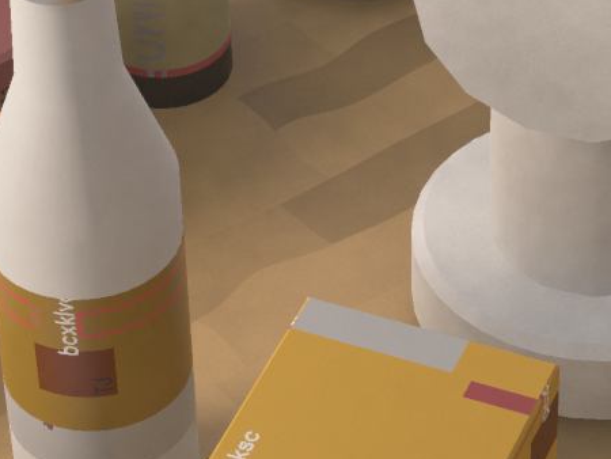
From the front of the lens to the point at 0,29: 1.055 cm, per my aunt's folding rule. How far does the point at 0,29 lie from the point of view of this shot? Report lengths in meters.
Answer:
About 1.055 m, going by the photo. Is 1.055 cm a typo?
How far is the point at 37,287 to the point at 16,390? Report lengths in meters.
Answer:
approximately 0.054 m
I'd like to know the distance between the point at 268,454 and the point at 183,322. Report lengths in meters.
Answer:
approximately 0.219 m
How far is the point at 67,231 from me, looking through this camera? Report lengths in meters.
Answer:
approximately 0.916 m
